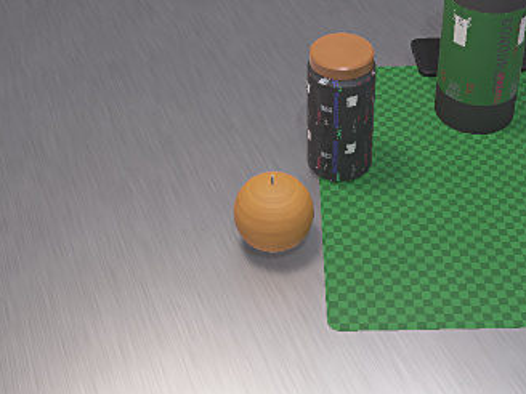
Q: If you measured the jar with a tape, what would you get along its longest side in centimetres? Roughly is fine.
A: 15 centimetres
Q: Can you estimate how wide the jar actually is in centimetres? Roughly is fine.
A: 7 centimetres
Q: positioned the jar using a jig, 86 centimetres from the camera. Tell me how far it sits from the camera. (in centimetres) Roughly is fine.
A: 86 centimetres
